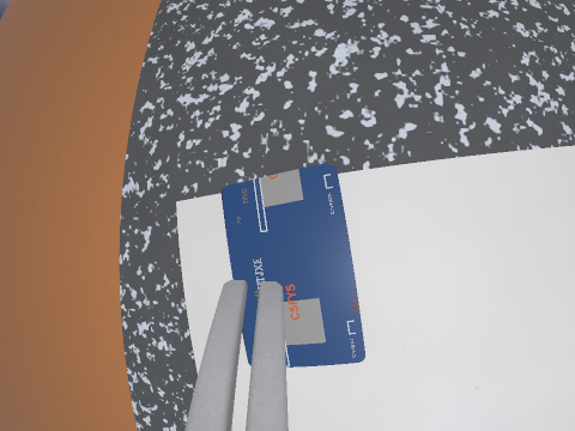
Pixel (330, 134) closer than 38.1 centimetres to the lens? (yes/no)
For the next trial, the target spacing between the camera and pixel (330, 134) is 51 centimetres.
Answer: Yes.
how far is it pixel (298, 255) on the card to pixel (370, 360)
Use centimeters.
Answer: 5.5
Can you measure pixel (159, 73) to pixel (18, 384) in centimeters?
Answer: 247
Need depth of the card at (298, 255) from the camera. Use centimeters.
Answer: 12.7
